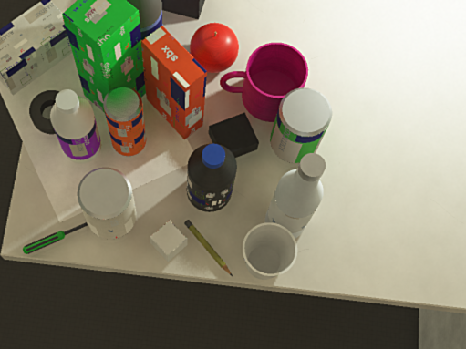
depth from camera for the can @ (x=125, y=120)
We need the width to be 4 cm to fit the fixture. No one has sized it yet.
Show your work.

Physical span ≈ 5.0 cm
Edge pixels: (107, 123), (143, 118)
Span in pixels = √((143 − 107)² + (123 − 118)²) = 36 px
Focal length ≈ 720 px
Distance = focal length × physical span ÷ span in pixels = 720 × 5.0 ÷ 36 = 100.0 cm
